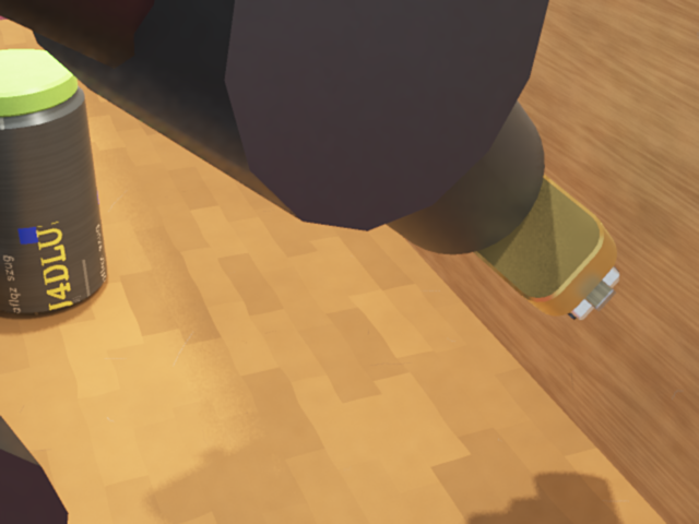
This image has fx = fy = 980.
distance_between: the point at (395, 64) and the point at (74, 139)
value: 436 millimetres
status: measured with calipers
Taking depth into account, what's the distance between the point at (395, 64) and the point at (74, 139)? 436 millimetres
